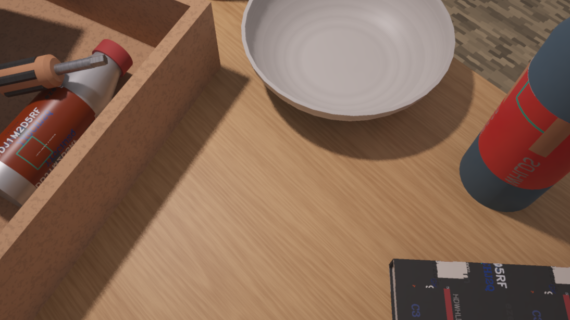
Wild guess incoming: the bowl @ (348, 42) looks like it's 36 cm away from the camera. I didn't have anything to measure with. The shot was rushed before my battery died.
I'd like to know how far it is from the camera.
The depth is 43.3 cm.
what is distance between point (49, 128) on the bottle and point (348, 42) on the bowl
I get 25.6 cm.
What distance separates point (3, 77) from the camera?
It's roughly 33.2 cm from the lens.
